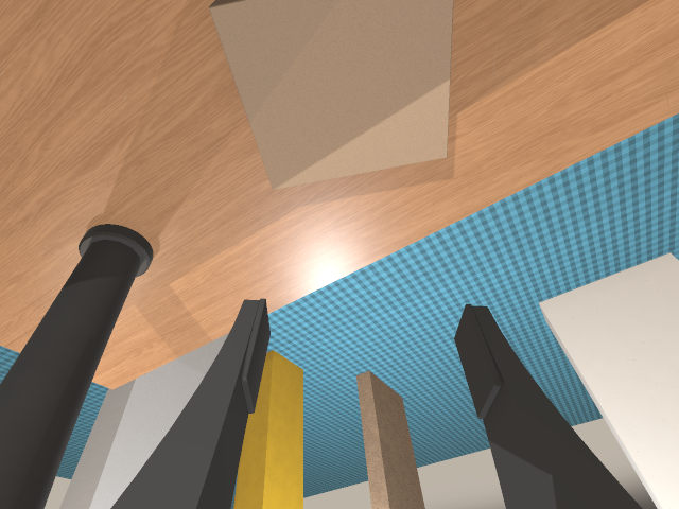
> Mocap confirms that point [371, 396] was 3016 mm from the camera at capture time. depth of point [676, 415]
1924 mm.
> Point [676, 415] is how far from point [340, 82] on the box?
2569 mm.
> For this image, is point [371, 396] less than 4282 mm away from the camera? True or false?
True.
